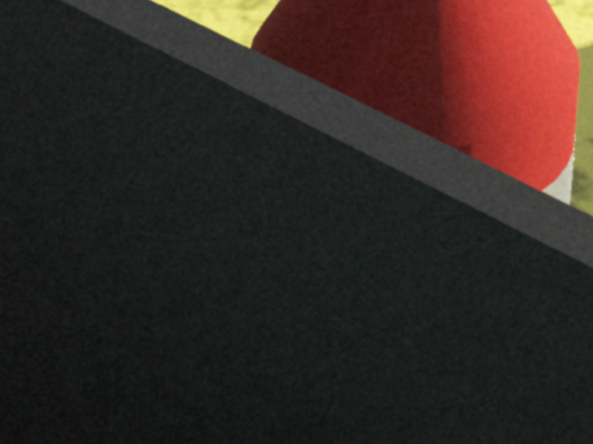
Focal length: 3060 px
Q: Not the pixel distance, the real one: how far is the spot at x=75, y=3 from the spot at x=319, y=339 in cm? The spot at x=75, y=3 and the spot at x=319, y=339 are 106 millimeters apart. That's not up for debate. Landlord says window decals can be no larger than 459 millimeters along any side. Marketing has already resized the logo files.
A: 10.6 cm
